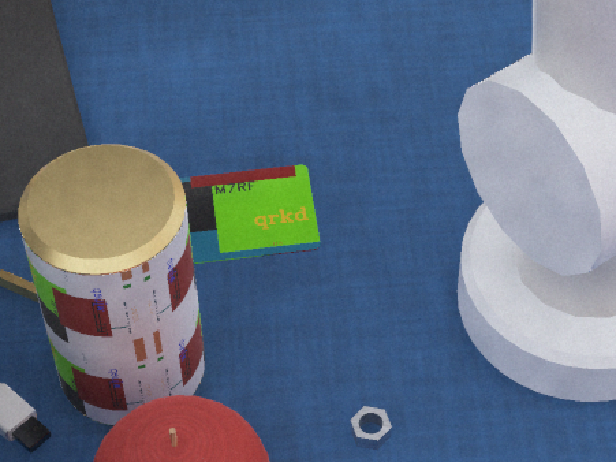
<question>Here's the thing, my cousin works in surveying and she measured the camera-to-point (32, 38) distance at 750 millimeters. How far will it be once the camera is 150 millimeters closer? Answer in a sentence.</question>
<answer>Going by the figure you gave, it's 600 millimeters.</answer>
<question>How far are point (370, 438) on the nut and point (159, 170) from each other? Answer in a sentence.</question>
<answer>It comes to 140 millimeters.</answer>
